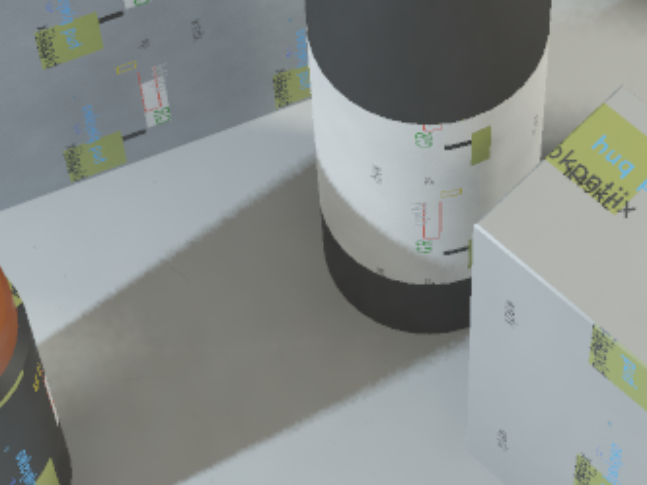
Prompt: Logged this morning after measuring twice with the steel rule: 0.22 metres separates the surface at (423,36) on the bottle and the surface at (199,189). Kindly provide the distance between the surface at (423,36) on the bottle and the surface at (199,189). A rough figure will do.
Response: 0.22 metres

